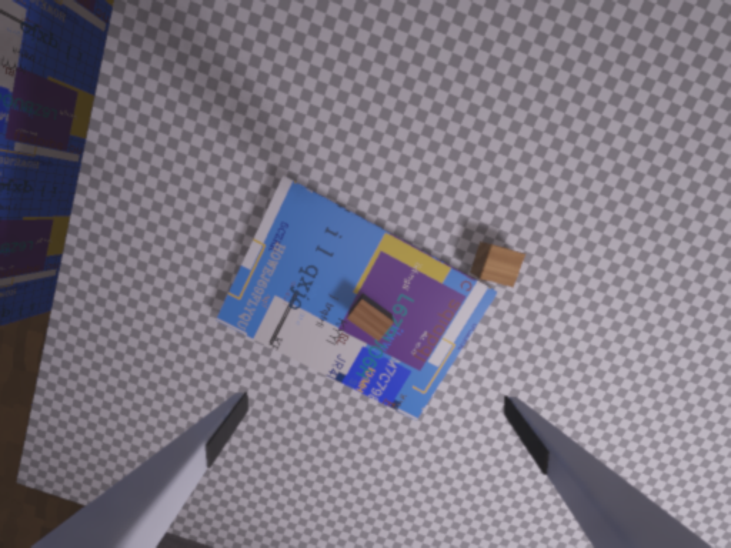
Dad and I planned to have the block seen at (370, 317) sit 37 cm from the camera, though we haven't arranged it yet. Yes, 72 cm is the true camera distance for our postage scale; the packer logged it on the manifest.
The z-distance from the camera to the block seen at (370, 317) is 24.4 cm.
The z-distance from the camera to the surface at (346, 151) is 25.6 cm.
